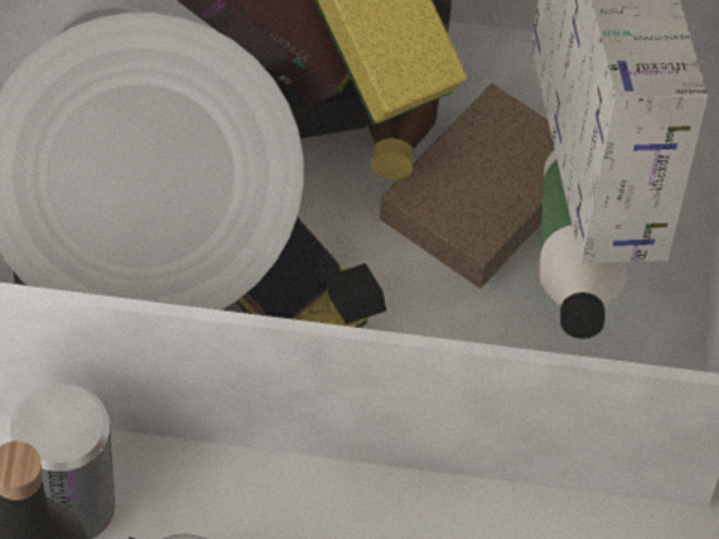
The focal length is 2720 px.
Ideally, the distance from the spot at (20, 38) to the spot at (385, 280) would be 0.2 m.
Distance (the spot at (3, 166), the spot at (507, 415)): 0.4 m.
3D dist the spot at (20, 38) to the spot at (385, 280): 0.4 m.
